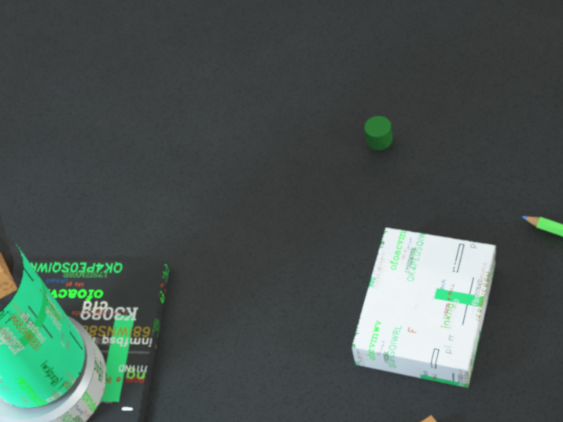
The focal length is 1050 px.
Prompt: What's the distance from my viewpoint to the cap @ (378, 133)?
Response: approximately 785 millimetres

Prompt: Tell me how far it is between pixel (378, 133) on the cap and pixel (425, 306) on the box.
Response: approximately 157 millimetres

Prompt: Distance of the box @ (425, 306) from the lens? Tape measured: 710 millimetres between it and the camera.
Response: 710 millimetres

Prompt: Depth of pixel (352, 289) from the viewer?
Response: approximately 759 millimetres

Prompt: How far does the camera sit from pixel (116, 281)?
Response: approximately 783 millimetres

